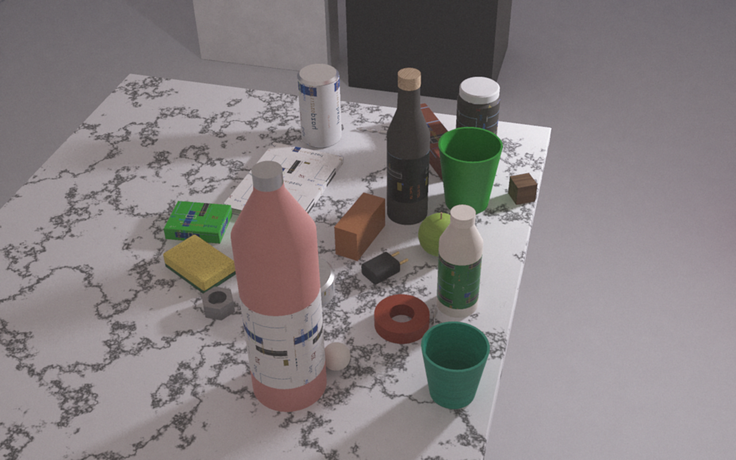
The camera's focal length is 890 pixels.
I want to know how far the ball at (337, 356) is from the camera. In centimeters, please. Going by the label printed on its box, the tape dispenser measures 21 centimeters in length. 105 centimeters.
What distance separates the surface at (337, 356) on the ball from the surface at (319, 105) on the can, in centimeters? 48 centimeters.
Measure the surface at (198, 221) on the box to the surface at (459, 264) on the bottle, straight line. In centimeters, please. 40 centimeters.
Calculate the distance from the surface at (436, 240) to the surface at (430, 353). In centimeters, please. 21 centimeters.
